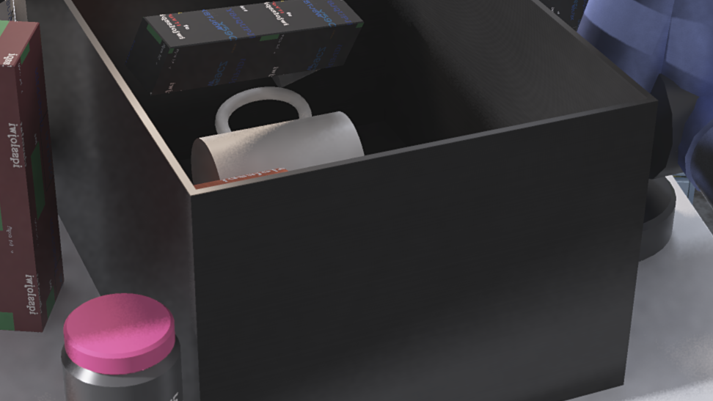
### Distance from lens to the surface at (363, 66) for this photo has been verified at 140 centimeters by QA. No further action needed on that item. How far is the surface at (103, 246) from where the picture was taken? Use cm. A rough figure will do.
117 centimeters

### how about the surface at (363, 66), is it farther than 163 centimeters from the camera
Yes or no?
no

